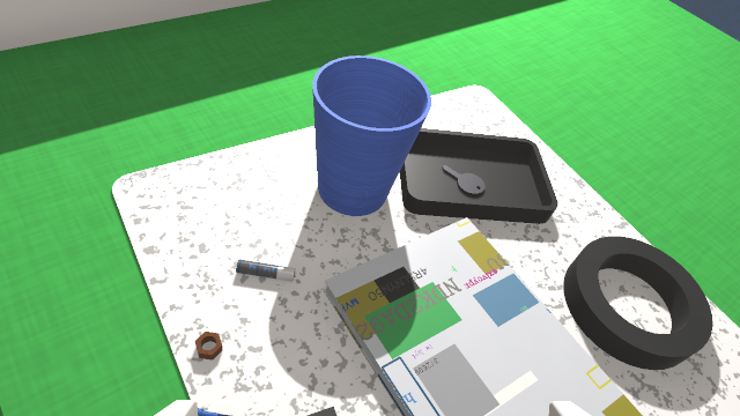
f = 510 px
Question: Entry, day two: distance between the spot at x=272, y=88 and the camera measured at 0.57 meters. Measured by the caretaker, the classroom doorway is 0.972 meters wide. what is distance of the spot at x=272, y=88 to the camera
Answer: 0.57 meters

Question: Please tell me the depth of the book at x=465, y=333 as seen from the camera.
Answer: Around 0.391 meters

